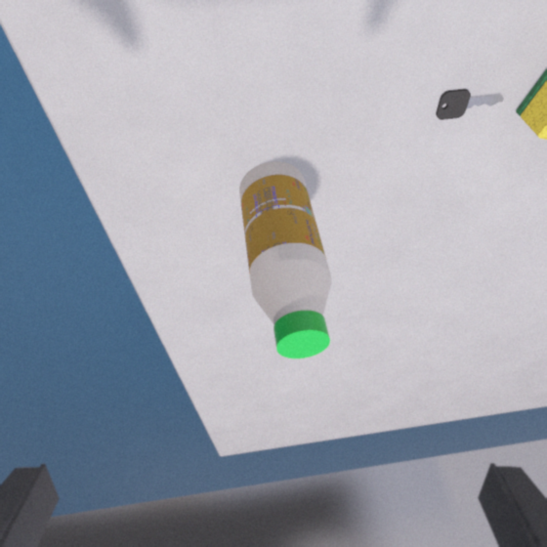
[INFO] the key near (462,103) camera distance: 28.4 centimeters
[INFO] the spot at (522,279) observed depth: 46 centimeters
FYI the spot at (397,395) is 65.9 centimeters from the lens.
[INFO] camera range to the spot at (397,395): 65.9 centimeters
